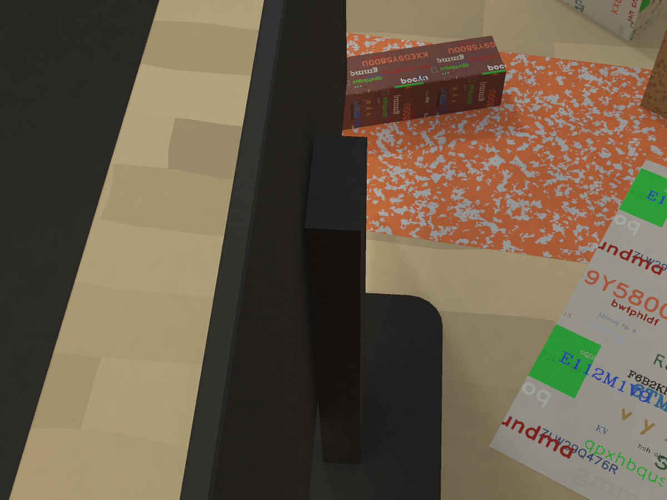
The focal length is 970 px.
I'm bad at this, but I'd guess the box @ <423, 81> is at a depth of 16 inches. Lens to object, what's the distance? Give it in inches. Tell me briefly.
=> Looks like 31.7 inches.
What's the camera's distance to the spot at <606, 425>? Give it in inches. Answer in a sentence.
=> It's roughly 26.5 inches from the lens.
